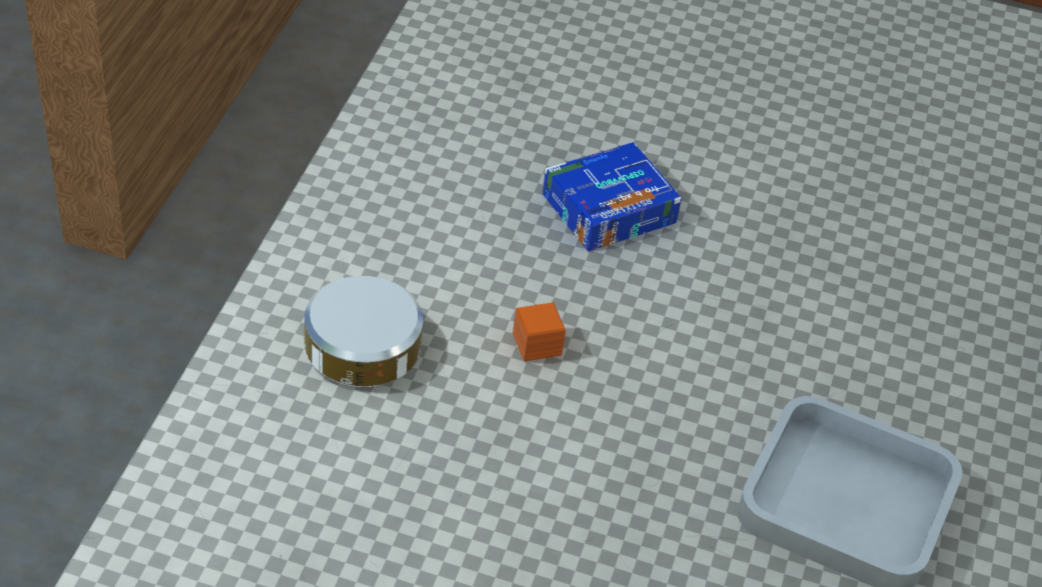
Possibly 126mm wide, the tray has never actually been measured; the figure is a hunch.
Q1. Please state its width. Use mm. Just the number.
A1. 128

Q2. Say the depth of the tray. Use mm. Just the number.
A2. 1134

